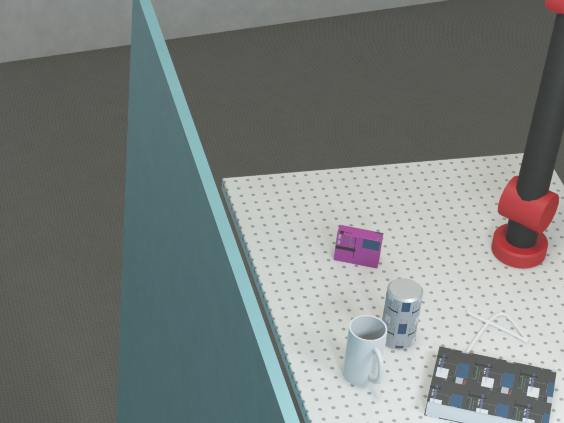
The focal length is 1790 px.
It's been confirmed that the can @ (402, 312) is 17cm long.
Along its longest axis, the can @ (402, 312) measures 17cm.
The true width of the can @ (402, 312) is 8cm.
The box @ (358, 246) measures 11cm across.
